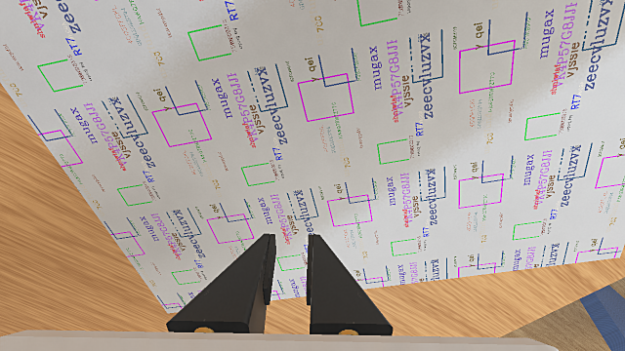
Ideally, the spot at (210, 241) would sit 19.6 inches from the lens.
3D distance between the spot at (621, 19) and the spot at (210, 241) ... 8.9 inches
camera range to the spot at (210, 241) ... 9.4 inches
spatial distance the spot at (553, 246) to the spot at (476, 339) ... 7.2 inches
